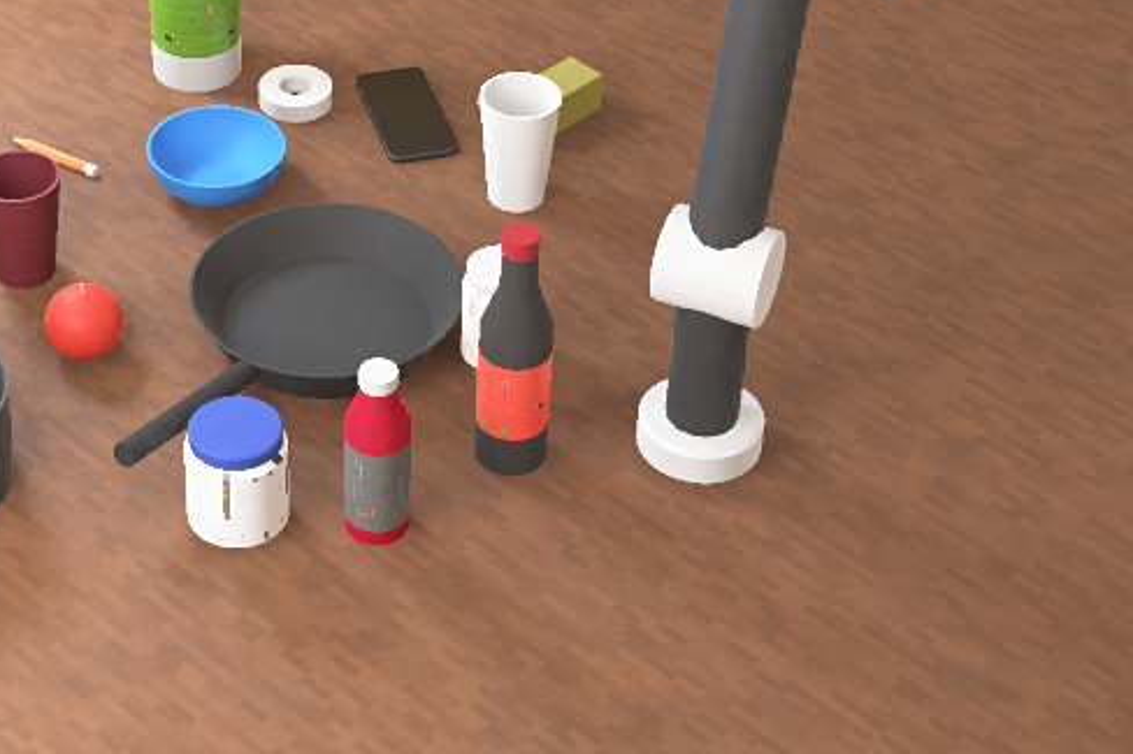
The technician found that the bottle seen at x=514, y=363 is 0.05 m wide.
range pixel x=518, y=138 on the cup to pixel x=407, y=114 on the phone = 0.17 m
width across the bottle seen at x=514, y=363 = 0.05 m
